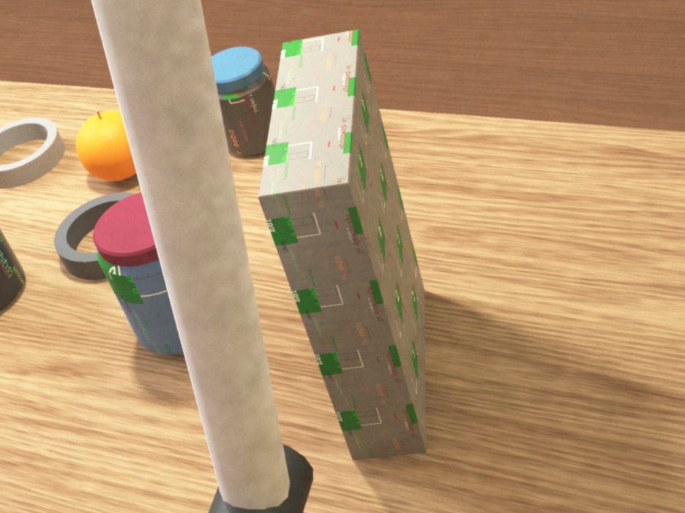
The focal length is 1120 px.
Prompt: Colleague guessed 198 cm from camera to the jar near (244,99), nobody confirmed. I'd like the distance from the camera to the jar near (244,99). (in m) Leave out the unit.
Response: 1.11

